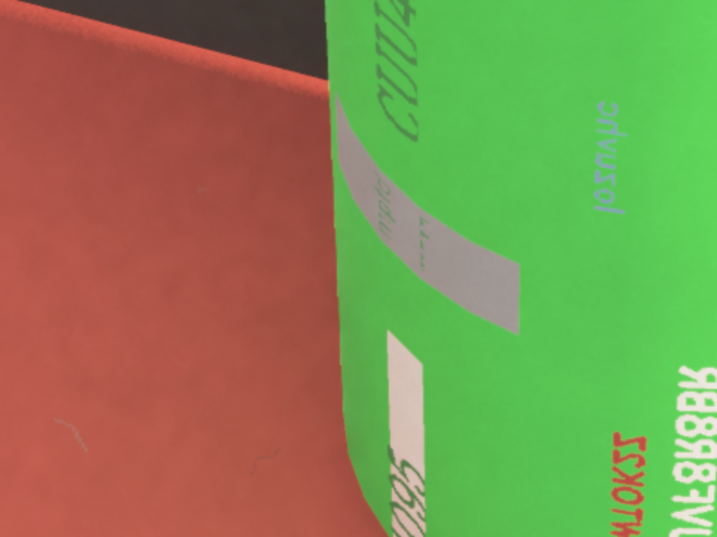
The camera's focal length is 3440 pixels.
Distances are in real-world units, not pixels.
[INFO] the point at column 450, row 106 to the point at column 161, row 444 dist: 9.6 cm
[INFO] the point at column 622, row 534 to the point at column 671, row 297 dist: 3.9 cm
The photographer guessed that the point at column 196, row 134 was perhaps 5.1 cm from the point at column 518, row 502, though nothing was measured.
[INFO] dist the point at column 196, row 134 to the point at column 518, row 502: 10.3 cm
